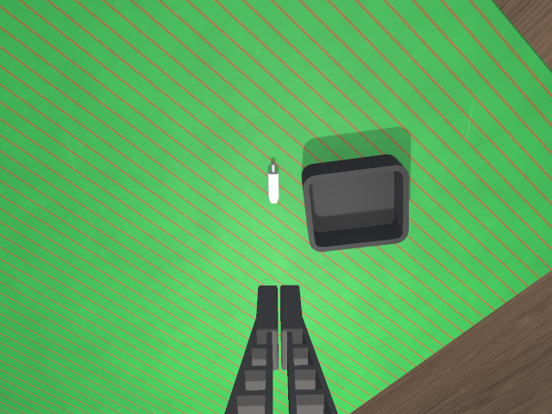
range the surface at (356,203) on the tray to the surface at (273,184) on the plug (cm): 10.3
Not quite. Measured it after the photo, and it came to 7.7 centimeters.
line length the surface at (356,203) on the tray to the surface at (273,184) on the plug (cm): 7.7
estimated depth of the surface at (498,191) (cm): 33.2
